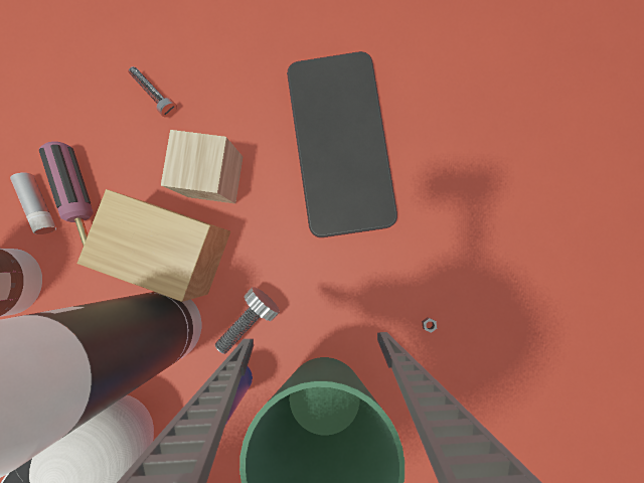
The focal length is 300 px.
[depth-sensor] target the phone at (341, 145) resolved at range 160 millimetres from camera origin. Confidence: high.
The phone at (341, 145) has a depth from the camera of 160 millimetres.
